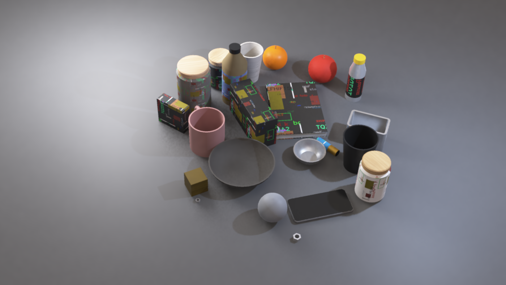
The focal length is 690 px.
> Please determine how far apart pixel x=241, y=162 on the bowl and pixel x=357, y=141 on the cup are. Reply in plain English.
In the real scene, pixel x=241, y=162 on the bowl and pixel x=357, y=141 on the cup are separated by 0.29 m, point to point.
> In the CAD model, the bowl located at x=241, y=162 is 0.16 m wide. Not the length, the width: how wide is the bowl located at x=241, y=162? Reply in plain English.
The bowl located at x=241, y=162 has a width of 0.16 m.
